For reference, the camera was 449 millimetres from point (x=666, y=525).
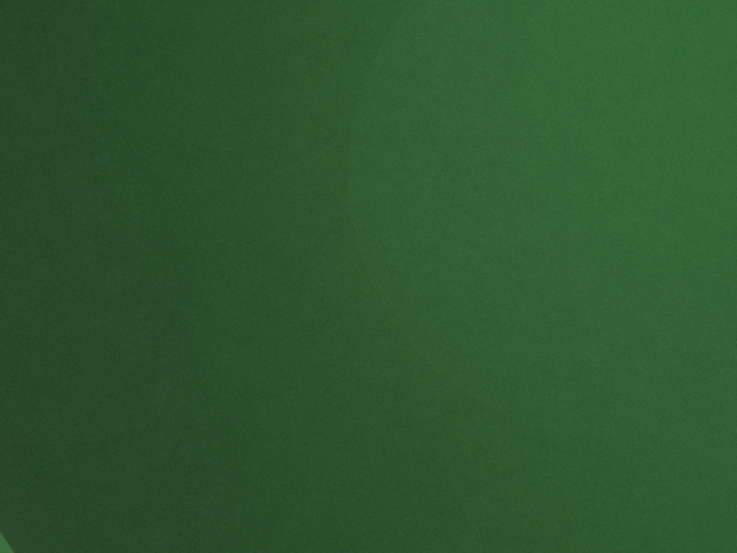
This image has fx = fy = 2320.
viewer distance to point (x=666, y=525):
449 millimetres
